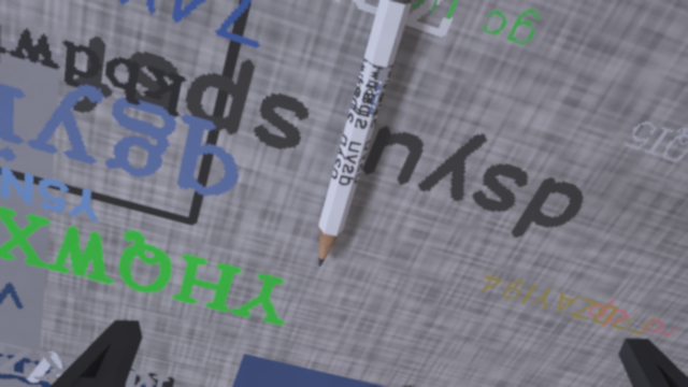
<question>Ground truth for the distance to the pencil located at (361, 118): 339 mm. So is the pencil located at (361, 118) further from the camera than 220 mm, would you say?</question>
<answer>Yes.</answer>
